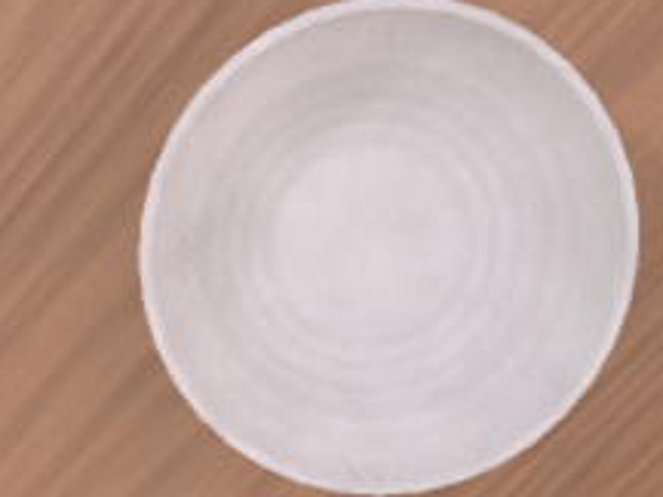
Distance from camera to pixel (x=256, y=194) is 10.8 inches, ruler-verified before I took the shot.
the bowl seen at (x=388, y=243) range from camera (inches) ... 11.1
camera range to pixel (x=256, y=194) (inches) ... 10.8
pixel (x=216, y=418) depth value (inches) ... 9.8
